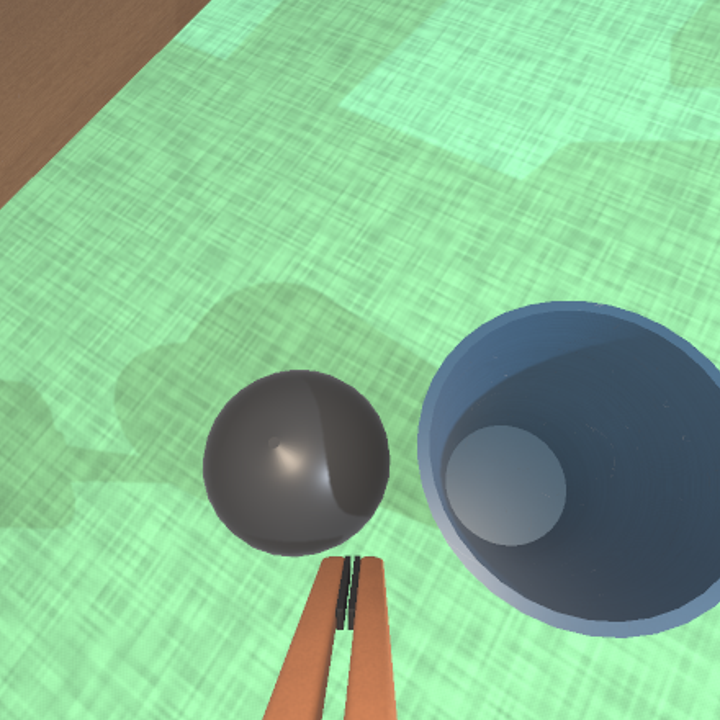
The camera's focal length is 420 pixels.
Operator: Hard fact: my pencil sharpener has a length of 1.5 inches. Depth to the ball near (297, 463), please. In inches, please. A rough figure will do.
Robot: 5 inches.
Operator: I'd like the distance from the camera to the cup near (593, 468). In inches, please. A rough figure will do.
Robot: 6 inches.
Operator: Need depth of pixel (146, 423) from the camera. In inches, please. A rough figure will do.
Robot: 8 inches.
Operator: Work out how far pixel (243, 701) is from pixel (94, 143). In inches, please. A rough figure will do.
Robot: 12 inches.
